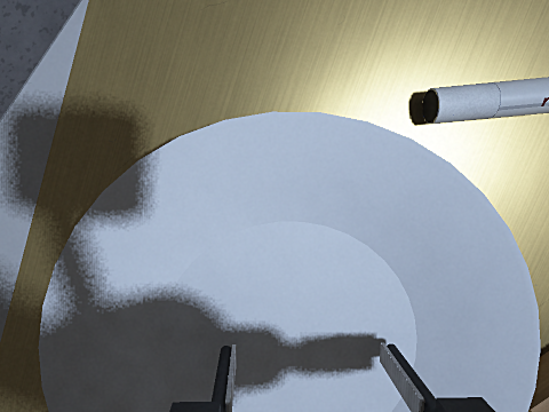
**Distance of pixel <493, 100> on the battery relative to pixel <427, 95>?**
24 millimetres

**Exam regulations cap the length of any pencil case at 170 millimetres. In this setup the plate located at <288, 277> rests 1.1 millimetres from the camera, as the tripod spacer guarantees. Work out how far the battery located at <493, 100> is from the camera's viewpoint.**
134 millimetres

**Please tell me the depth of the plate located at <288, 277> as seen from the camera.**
It looks closer to 152 millimetres, so I'd double-check that 1.1 millimetres.

